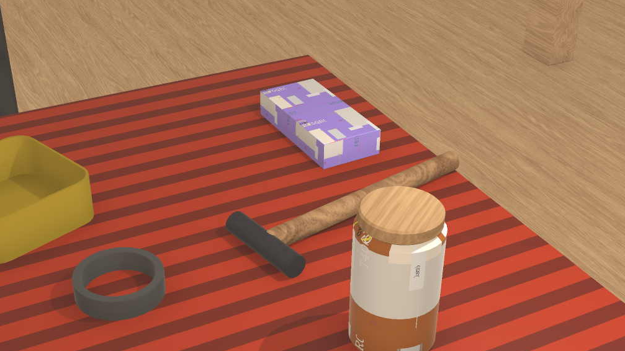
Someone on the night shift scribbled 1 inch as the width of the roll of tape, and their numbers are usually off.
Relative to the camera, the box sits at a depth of 47.8 inches.
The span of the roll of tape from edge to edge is 3.6 inches.
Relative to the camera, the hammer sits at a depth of 41.7 inches.
